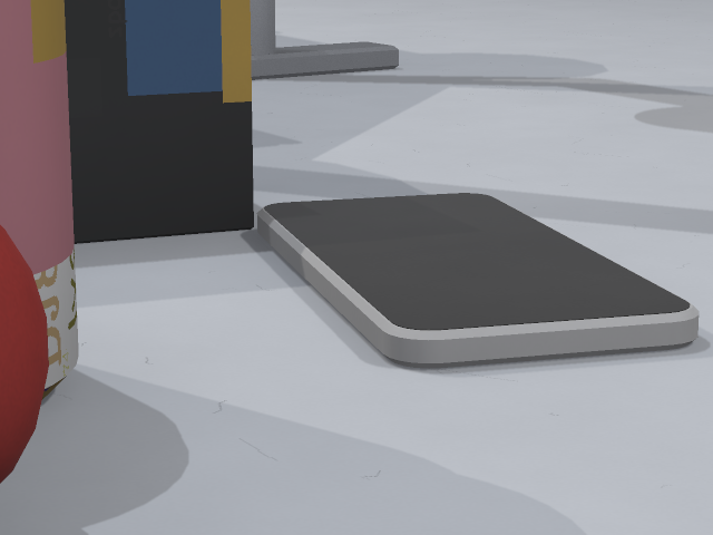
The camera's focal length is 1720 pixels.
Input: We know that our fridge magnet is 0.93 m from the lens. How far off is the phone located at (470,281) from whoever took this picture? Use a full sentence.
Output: The camera is separated from the phone located at (470,281) by 0.397 m.
